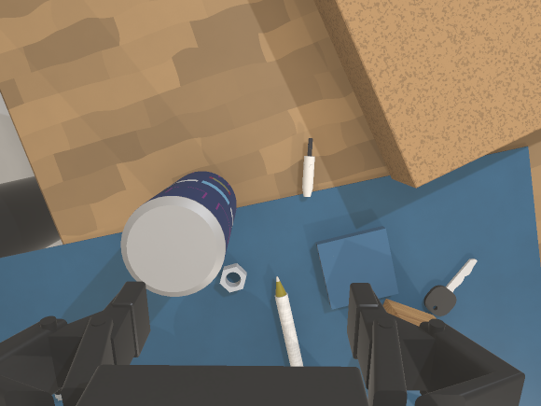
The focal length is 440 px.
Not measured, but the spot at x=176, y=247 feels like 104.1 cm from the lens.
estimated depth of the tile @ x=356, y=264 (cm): 35.7
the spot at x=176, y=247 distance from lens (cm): 22.2
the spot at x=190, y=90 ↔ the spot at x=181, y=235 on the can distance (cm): 15.9
